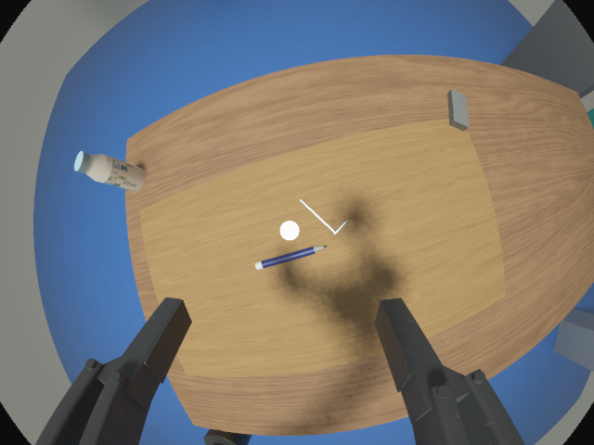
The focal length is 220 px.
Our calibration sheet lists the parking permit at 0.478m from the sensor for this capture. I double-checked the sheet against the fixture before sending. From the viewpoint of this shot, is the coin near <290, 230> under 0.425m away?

yes

